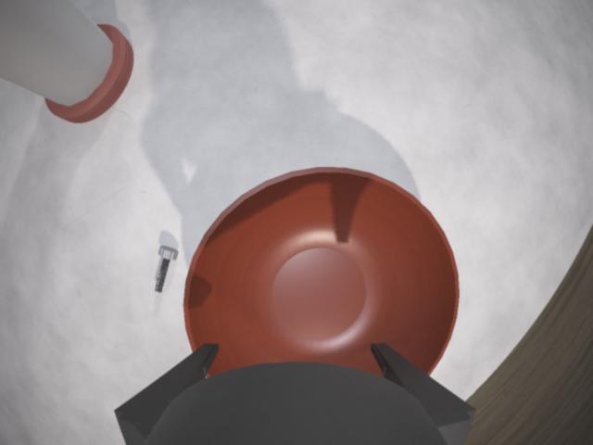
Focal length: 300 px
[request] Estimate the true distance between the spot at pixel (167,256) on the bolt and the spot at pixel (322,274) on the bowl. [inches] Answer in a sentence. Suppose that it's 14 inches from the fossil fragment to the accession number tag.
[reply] Measured point to point, the spot at pixel (167,256) on the bolt and the spot at pixel (322,274) on the bowl are 4.3 inches apart.
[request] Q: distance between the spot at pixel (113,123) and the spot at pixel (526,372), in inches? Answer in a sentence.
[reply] As the crow flies, the spot at pixel (113,123) to the spot at pixel (526,372) is 73.3 inches.
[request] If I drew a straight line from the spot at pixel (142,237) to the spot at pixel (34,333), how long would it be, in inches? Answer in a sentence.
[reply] The straight-line distance between the spot at pixel (142,237) and the spot at pixel (34,333) is 6.9 inches.
